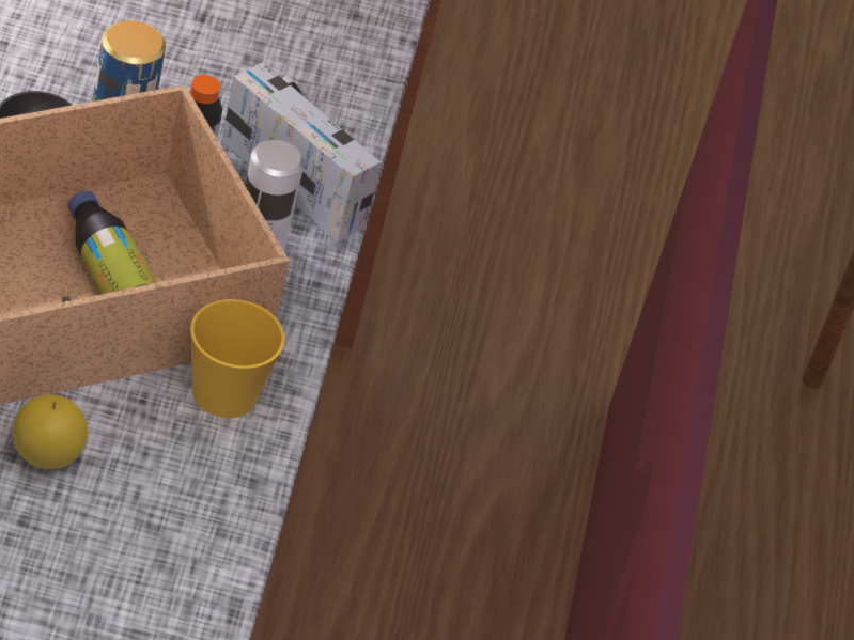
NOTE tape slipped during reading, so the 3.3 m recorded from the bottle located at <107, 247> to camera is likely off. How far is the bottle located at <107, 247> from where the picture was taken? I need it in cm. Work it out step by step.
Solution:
True size ≈ 5.2 cm
Opposite edges: (82, 257), (127, 231)
Apparent size = √((127 − 82)² + (257 − 231)²) = 52 px
Focal length ≈ 3260 px
Depth = focal length × true size ÷ apparent size = 3260 × 5.2 ÷ 52 = 326.0 cm
